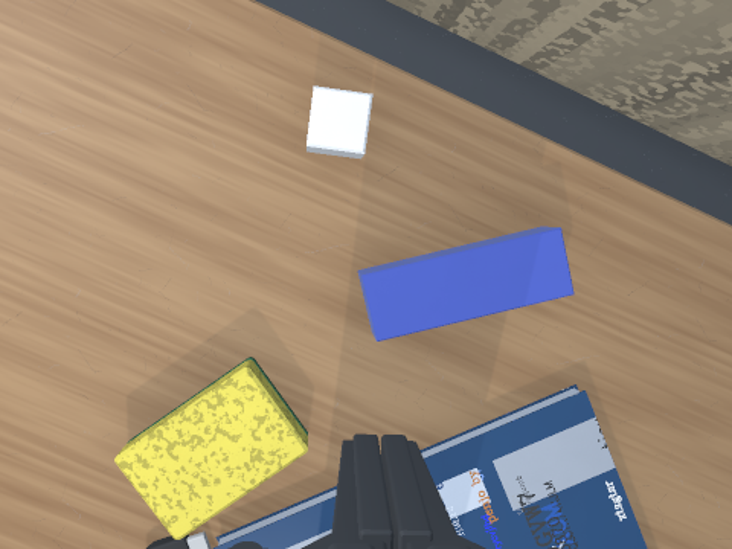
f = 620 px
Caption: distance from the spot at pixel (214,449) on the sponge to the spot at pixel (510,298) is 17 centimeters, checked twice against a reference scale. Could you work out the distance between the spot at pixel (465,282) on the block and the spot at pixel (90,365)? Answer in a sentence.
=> It comes to 20.6 centimeters.
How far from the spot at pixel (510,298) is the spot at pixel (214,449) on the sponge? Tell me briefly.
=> From what you told me, 17 centimeters.
